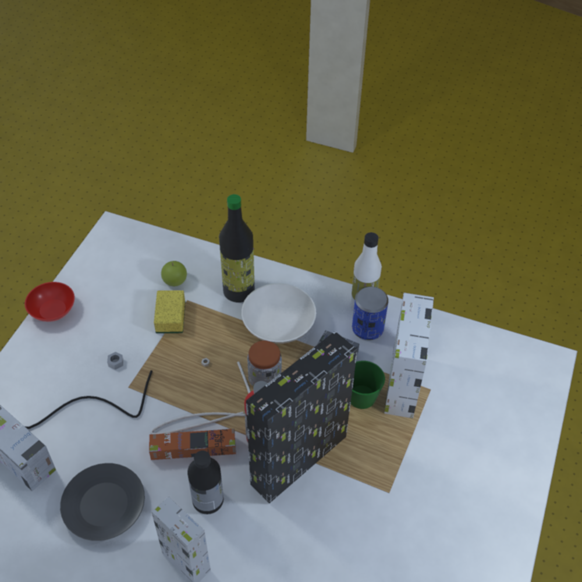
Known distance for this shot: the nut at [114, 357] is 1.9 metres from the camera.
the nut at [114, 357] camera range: 1.9 metres
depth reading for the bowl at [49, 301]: 2.01 metres
